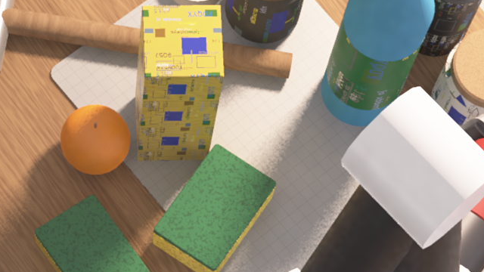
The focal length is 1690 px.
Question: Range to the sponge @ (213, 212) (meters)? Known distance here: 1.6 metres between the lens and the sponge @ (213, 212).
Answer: 1.6 metres.

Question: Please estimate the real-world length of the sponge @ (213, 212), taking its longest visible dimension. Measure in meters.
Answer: 0.1 metres.

